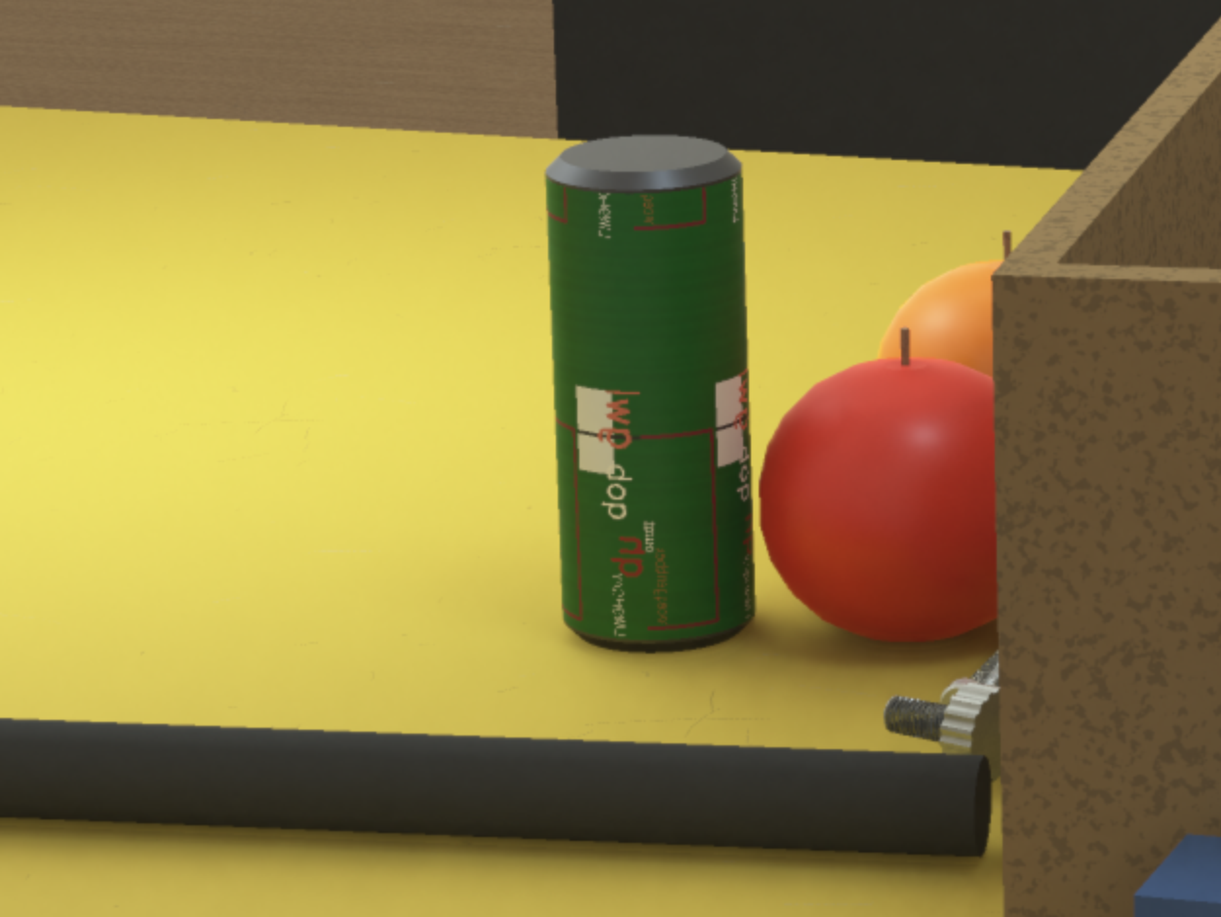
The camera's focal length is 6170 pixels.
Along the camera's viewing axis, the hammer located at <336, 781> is 5 feet out.
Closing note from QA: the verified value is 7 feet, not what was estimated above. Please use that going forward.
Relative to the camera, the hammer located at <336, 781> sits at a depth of 7 feet.
